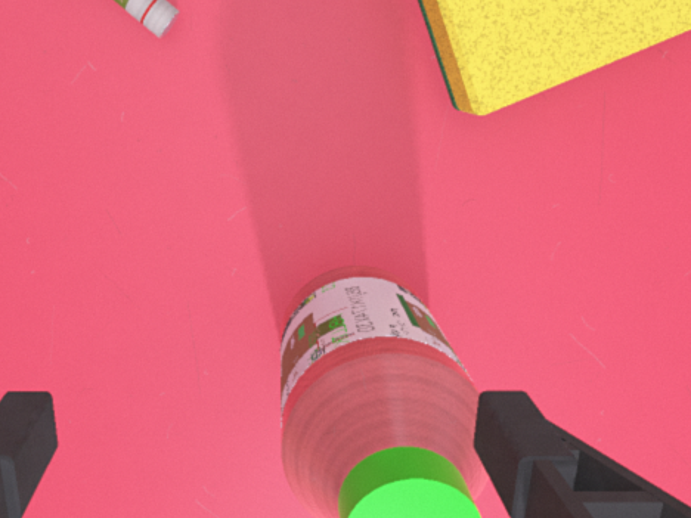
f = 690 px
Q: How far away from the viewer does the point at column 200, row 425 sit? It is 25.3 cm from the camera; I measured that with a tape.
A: 25.3 cm
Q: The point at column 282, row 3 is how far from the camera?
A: 21.7 cm
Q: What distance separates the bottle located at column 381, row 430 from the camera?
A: 15.5 cm
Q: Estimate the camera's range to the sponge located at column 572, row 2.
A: 20 cm
